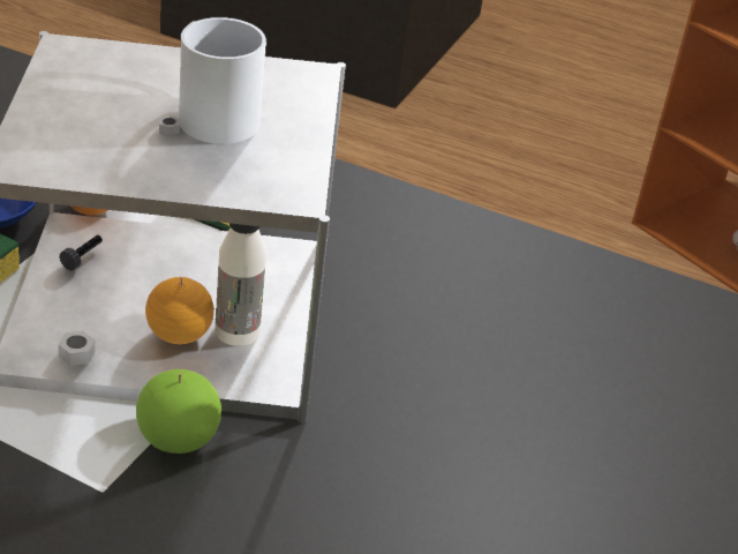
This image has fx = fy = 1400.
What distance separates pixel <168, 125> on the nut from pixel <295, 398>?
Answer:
0.3 m
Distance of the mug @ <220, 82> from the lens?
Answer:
1.28 m
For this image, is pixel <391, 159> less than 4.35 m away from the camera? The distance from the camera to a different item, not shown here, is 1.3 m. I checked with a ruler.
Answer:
yes
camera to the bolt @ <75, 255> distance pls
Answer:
1.5 m
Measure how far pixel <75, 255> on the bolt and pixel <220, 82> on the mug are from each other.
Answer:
0.32 m
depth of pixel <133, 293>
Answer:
1.49 m
